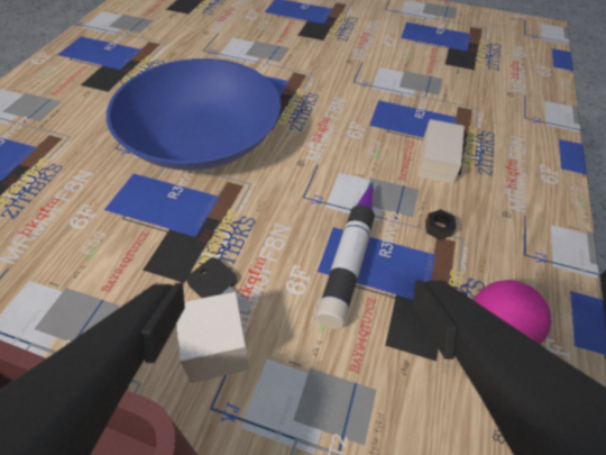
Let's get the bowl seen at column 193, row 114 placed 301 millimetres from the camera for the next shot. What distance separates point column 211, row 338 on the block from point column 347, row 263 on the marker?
Roughly 99 millimetres in a straight line.
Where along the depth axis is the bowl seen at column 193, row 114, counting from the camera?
Close to 391 millimetres.
